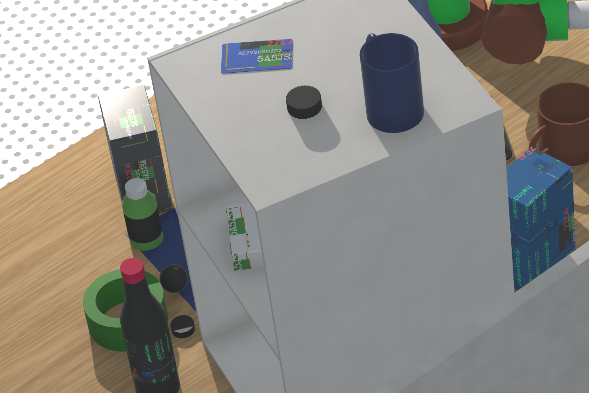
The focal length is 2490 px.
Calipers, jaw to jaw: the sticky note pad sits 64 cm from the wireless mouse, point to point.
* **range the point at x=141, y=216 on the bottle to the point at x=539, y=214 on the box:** 57 cm
